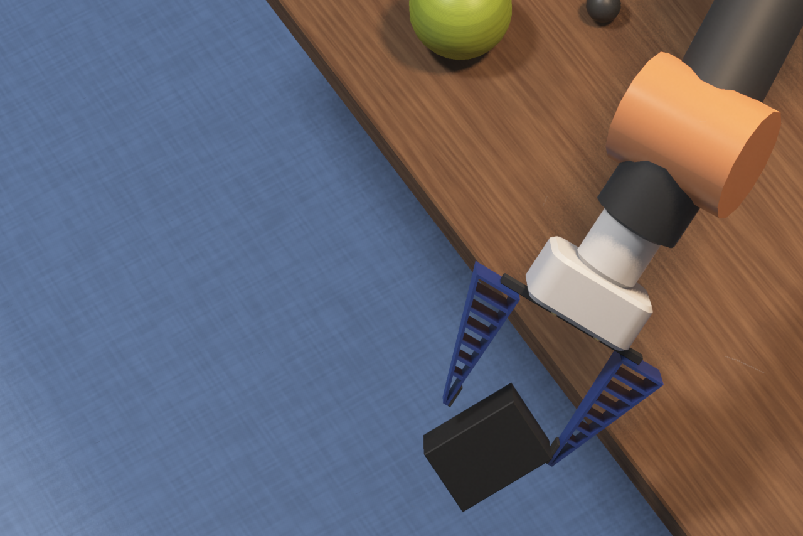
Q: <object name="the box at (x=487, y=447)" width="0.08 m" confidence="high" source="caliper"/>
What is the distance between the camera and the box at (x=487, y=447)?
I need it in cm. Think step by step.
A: Real span ≈ 8.0 cm (your figure)
Endpoints: (438, 476), (535, 418)
Span in the image = √((535 − 438)² + (476 − 418)²) = 113 px
Focal length ≈ 2690 px
Distance from the camera = focal length × real span ÷ span in the image = 2690 × 8.0 ÷ 113 = 190.4 cm
